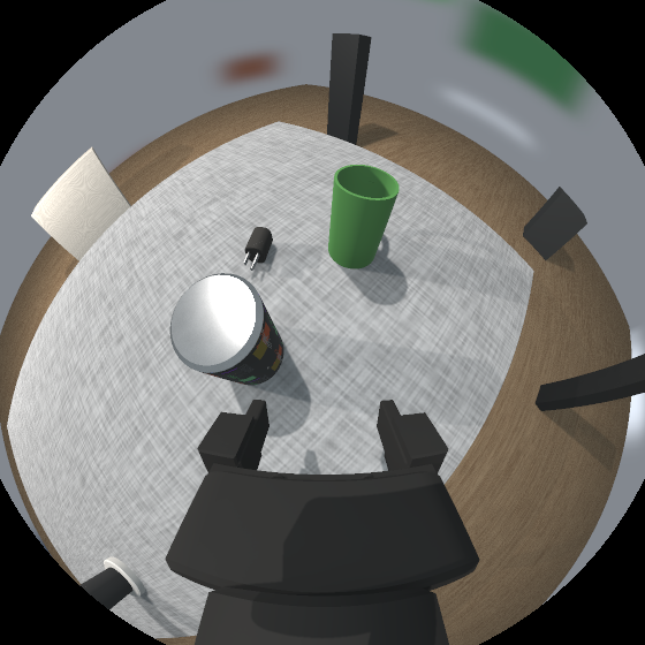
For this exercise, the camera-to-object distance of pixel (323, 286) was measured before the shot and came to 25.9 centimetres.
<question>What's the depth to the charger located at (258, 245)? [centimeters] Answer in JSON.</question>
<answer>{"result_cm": 24.1}</answer>
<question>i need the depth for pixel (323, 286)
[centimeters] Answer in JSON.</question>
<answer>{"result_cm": 25.9}</answer>
